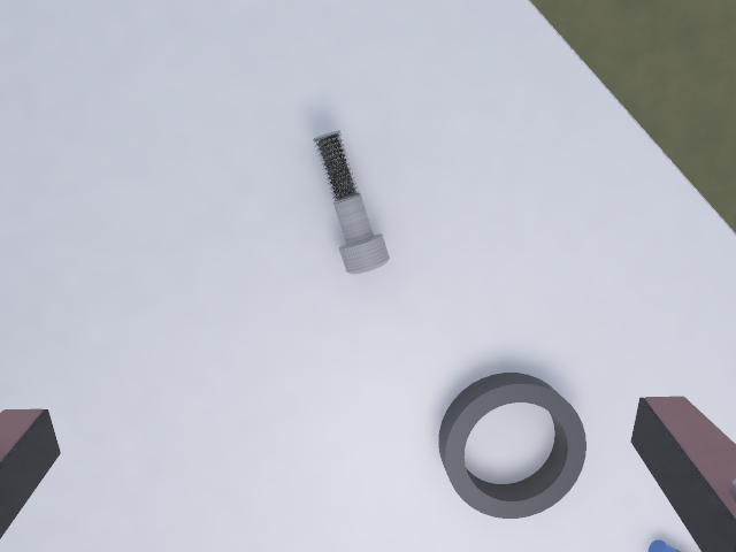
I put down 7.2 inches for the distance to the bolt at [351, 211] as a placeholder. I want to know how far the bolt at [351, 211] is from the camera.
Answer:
The camera sees the bolt at [351, 211] at a depth of 14.7 inches.
